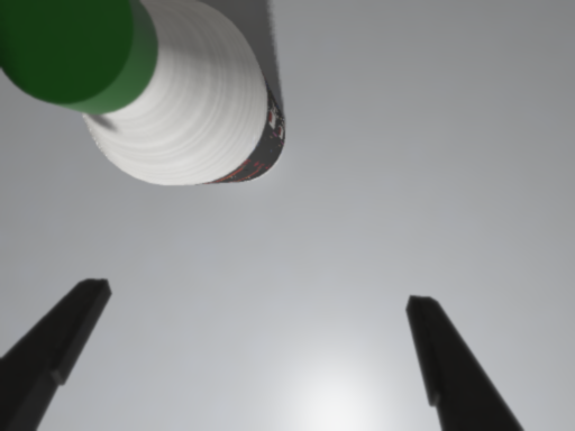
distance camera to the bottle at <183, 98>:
11 centimetres
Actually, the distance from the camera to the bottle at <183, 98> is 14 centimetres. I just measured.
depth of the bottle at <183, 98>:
14 centimetres
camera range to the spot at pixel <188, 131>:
15 centimetres
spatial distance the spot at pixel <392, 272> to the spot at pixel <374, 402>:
12 centimetres
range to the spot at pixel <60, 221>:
38 centimetres
